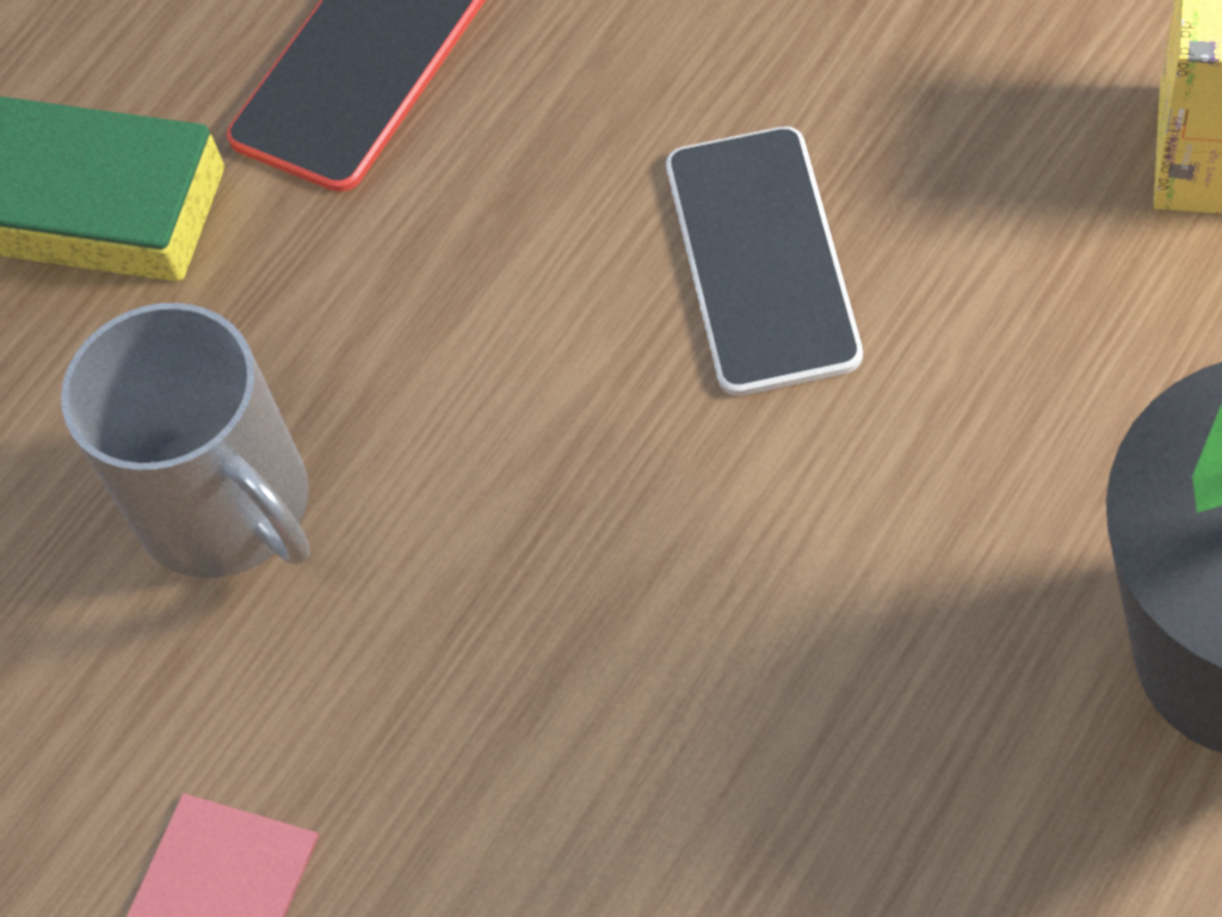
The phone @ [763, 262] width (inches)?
About 2.7 in.
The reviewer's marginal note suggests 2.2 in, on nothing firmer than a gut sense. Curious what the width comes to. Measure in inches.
About 2.7 in.
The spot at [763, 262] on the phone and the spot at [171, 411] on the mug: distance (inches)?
About 11.3 in.
